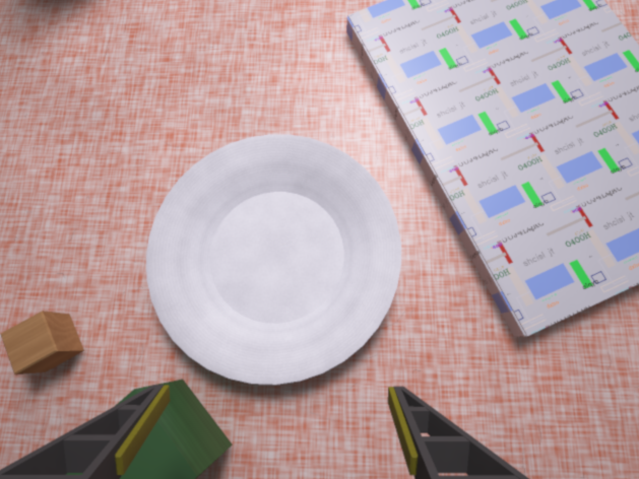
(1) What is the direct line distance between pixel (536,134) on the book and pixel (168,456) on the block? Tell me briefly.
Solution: Close to 0.254 metres.
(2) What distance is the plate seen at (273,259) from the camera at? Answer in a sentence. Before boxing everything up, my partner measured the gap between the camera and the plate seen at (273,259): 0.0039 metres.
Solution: Roughly 0.238 metres. The 0.0039 metres figure must have the wrong number or unit.
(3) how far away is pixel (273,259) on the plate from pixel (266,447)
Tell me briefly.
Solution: I get 0.102 metres.
